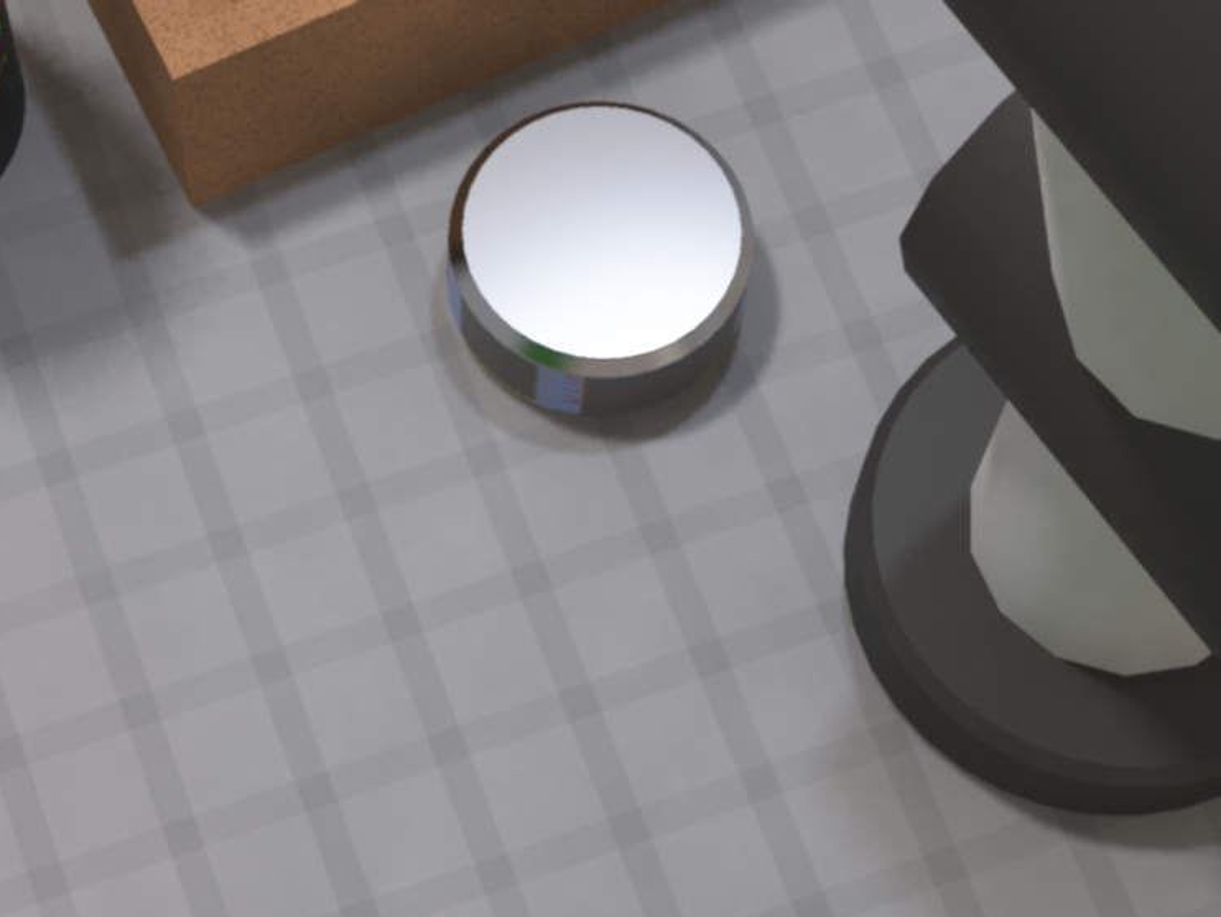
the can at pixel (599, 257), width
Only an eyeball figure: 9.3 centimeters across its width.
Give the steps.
Depth ≈ 89.3 cm
Endpoints: (448, 258), (752, 258)
Size in the image = 752 - 448 = 304 px
Focal length ≈ 3230 px
Physical size = depth × size in the image / focal length = 89.3 × 304 / 3230 = 8.4 cm
